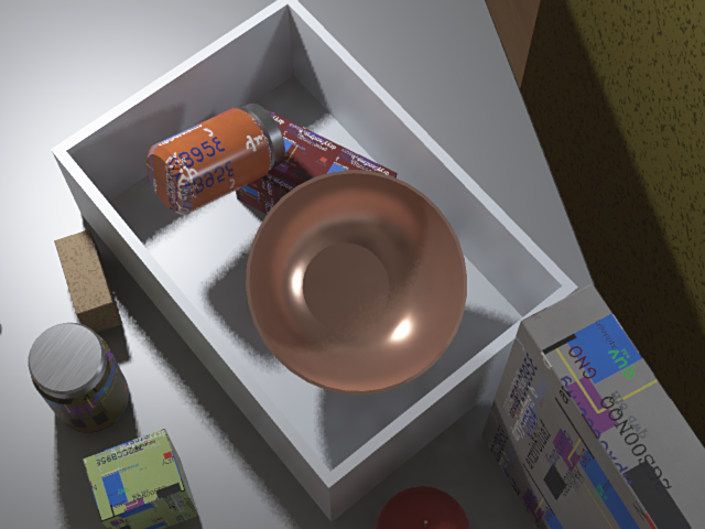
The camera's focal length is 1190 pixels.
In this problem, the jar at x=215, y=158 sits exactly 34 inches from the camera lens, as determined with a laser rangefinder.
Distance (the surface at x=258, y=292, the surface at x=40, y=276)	8 inches
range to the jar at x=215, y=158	34 inches
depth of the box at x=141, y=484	32 inches
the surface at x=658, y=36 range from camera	42 inches
